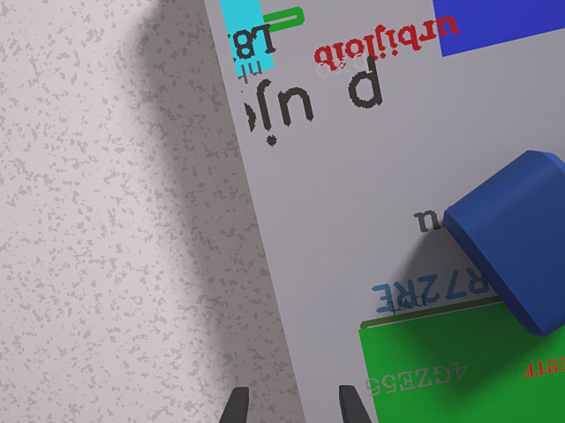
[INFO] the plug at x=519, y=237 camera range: 12 cm
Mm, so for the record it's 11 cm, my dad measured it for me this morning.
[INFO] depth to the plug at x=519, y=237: 11 cm
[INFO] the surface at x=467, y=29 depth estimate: 12 cm
